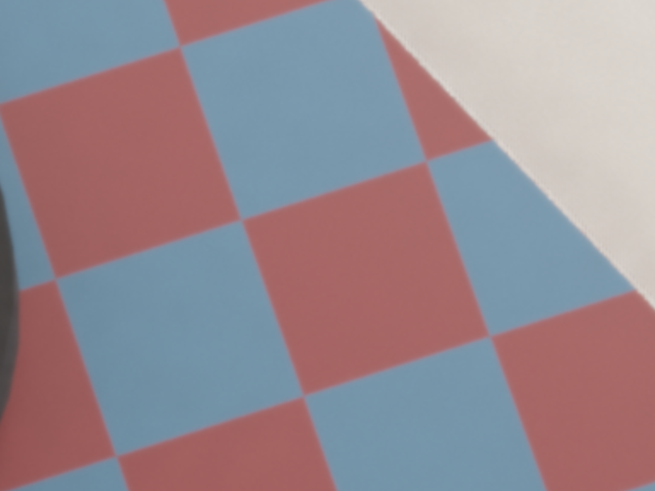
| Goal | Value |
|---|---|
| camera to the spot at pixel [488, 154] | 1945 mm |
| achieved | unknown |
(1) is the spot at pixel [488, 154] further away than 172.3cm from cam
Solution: No
